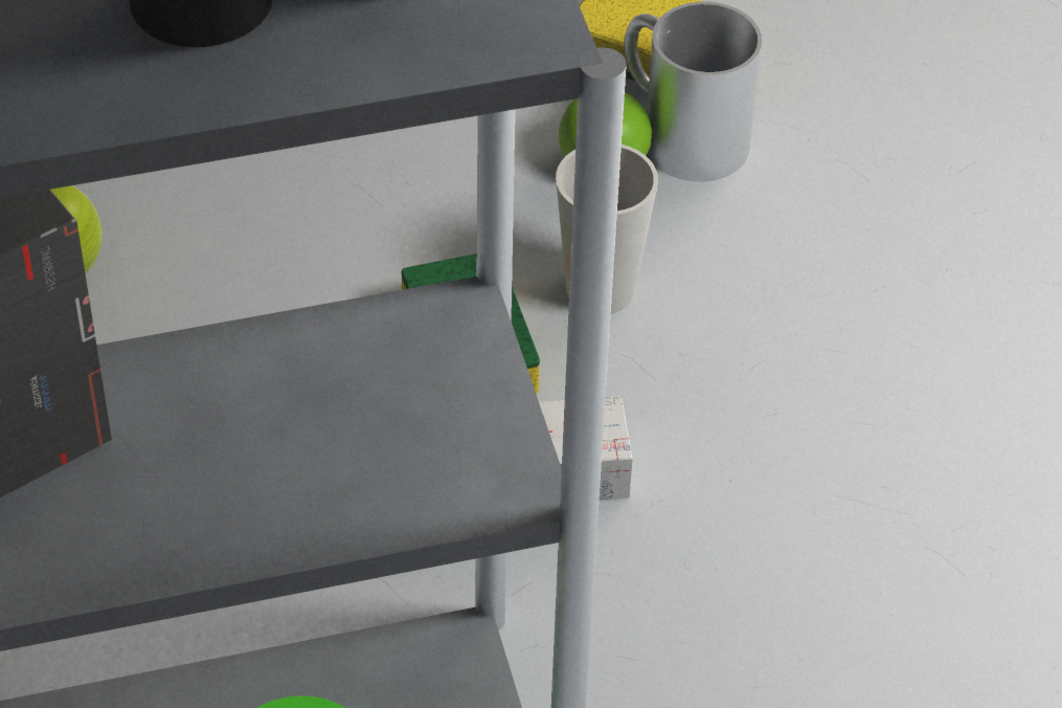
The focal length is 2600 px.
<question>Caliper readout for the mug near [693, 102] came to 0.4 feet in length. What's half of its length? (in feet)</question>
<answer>0.2 feet</answer>
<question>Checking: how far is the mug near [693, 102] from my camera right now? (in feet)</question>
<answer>5.7 feet</answer>
